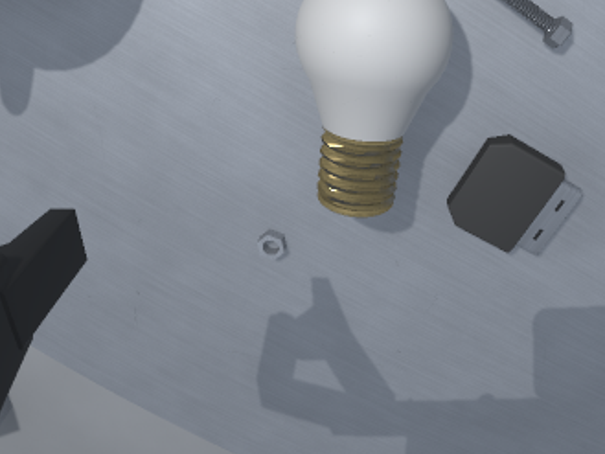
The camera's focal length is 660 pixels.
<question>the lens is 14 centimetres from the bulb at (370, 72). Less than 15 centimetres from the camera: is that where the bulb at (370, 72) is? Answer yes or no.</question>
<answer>yes</answer>
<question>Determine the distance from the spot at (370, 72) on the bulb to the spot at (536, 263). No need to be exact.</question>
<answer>9 centimetres</answer>
